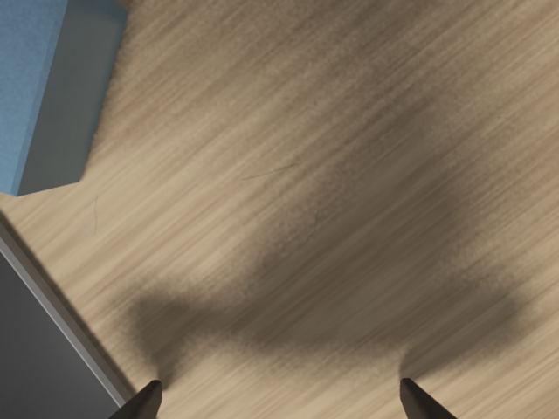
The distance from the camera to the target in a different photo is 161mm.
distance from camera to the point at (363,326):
158mm
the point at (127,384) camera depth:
160mm
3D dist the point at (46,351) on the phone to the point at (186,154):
84mm
